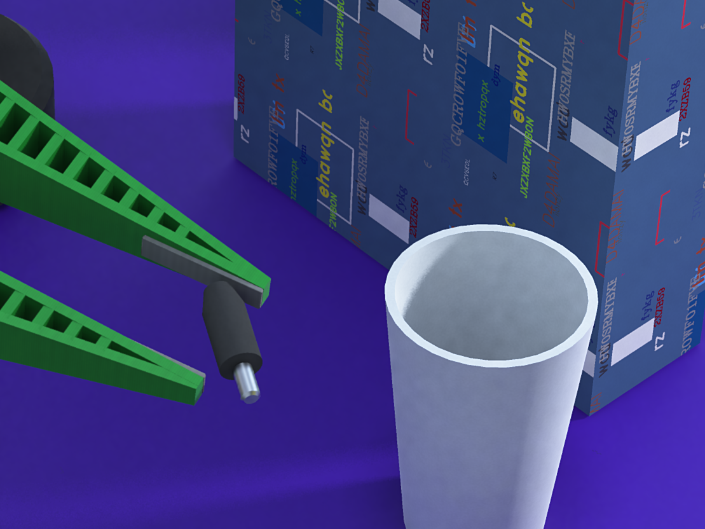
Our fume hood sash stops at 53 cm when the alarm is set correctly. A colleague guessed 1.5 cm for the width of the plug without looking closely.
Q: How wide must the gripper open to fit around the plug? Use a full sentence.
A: For the plug, the width is 1.2 cm.
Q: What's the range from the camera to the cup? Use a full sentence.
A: The distance from the camera to the cup is 102.8 cm.
